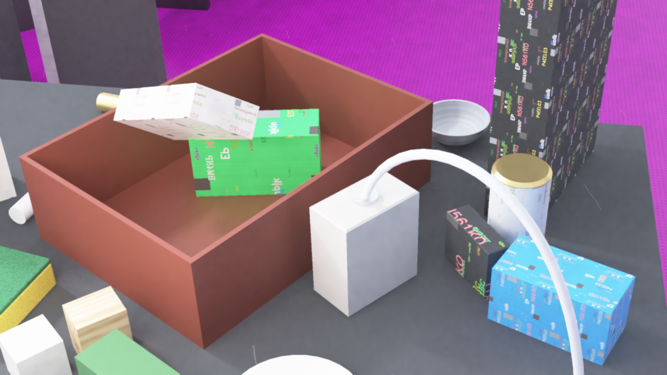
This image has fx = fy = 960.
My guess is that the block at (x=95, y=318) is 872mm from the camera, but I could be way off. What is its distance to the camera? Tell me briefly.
971mm from the camera.
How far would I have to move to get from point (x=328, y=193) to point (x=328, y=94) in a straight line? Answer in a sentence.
It's about 257mm.
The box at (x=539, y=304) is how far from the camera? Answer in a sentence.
I'd estimate 986mm.
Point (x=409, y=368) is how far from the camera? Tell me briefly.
986mm from the camera.
